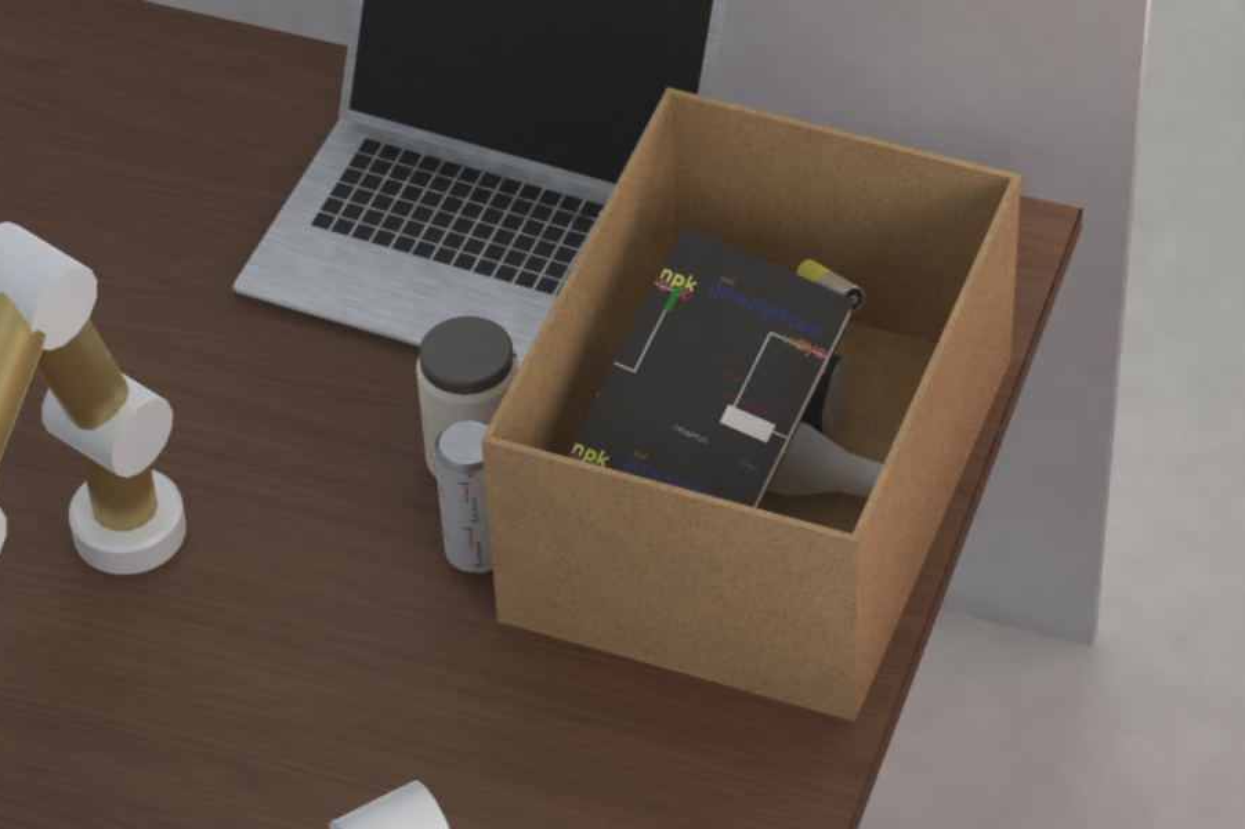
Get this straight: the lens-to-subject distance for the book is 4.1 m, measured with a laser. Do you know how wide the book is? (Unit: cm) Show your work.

Depth: about 410.0 cm, as given
Edge pixels: (627, 337), (799, 420)
Size in pixels = sqrt((799 - 627)^2 + (420 - 337)^2) = 191 px
Focal length: about 4220 px
Real size = depth * size in pixels / focal length = 410.0 * 191 / 4220 = 18.6 cm
